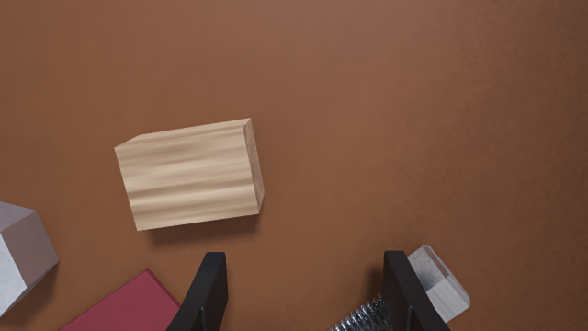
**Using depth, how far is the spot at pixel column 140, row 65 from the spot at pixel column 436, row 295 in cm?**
around 13.1 centimetres

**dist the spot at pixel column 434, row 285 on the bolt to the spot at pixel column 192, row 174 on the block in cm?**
around 8.9 centimetres

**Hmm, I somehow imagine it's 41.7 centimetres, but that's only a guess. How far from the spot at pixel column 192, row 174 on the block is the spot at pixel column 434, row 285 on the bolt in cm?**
around 8.9 centimetres

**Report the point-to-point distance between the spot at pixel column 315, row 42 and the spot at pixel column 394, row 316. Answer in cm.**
around 9.4 centimetres

